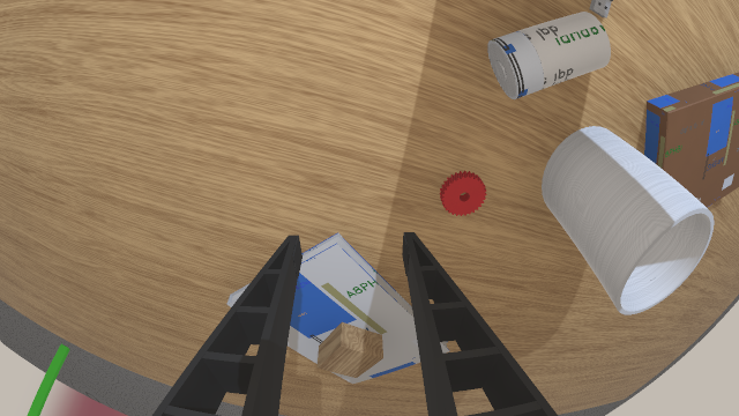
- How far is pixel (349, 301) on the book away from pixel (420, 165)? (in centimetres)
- 12 cm
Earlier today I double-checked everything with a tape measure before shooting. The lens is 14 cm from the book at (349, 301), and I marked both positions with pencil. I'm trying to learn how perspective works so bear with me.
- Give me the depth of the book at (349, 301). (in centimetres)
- 14 cm
